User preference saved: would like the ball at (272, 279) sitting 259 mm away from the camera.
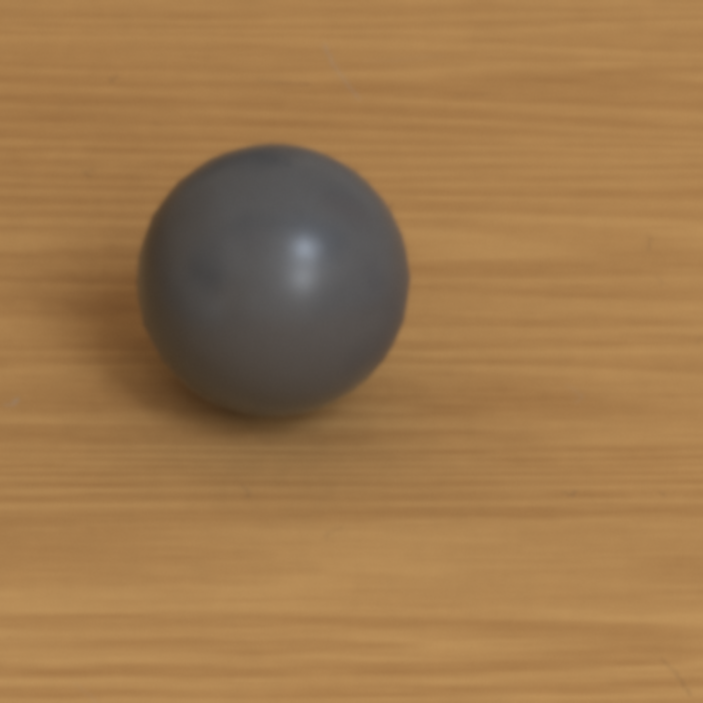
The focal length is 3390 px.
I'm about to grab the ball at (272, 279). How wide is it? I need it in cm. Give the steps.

Distance from the camera ≈ 52.4 cm
Opposite edges: (151, 340), (395, 218)
Span in pixels = √((395 - 151)² + (340 - 218)²) = 273 px
Actual span = distance from the camera · span in pixels / focal length = 52.4 · 273 / 3390 = 4.2 cm
